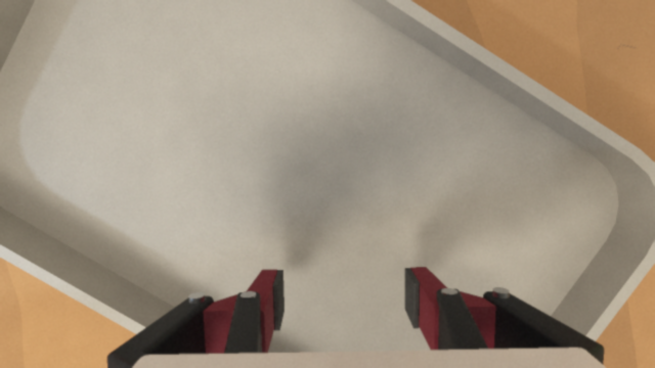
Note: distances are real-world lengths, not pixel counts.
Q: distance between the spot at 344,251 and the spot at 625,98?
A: 0.13 m
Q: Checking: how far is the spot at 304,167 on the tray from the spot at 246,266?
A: 0.05 m
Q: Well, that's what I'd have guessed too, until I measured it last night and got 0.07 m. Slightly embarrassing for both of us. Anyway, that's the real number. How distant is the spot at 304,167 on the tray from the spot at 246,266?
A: 0.07 m
